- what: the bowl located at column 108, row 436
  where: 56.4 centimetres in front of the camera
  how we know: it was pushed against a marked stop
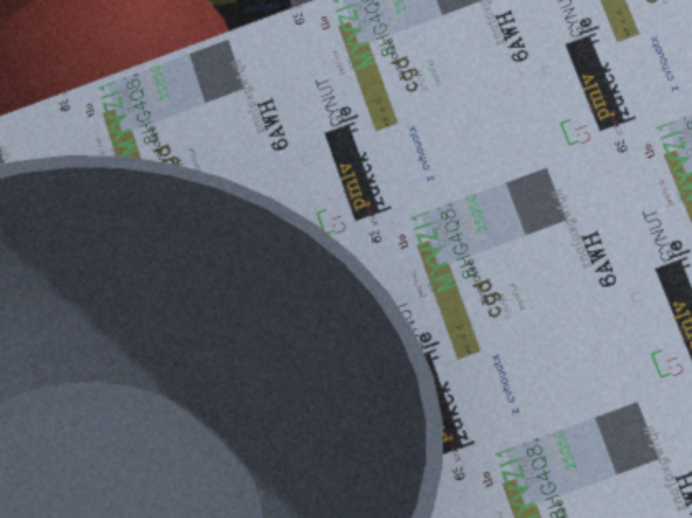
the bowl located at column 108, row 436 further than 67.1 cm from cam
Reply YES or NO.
NO.

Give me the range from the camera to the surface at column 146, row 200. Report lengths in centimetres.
56.4 cm.

